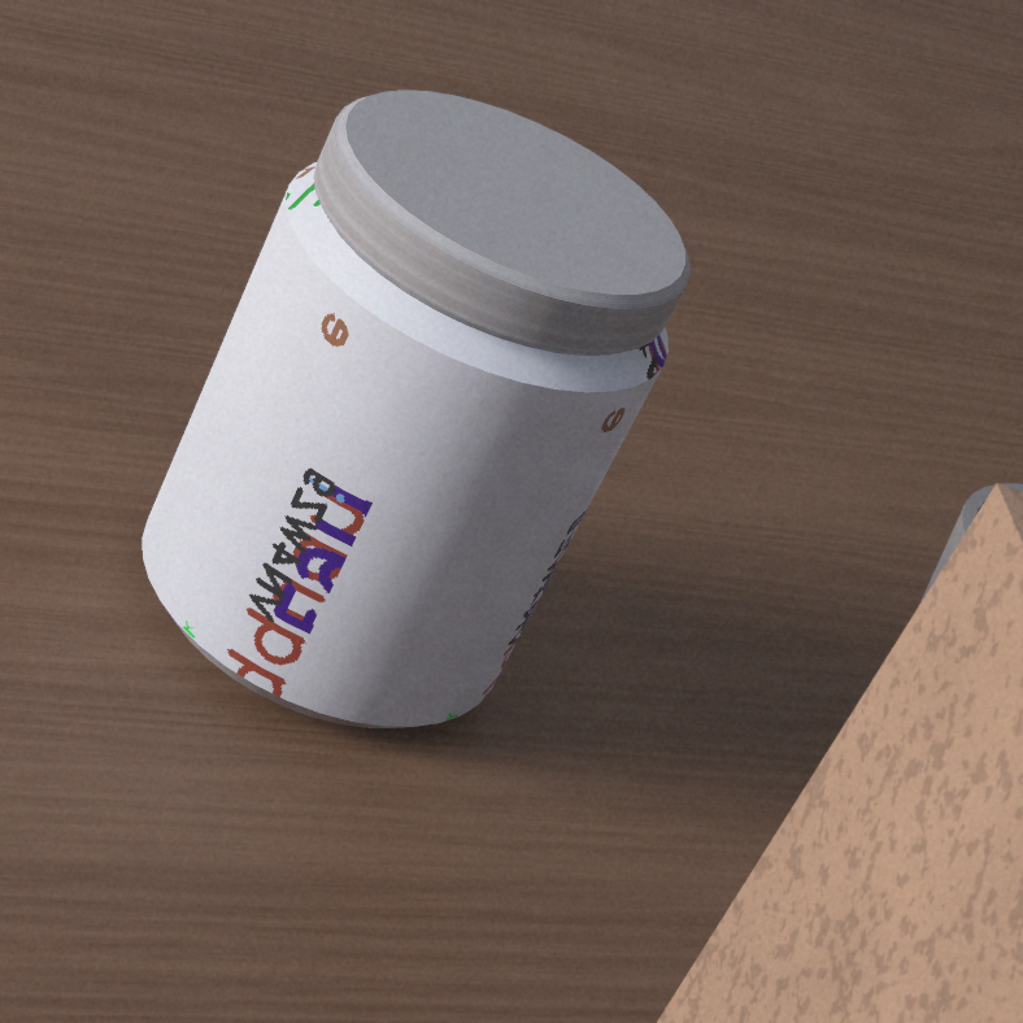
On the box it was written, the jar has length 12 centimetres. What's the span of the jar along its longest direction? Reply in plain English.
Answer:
12 centimetres.
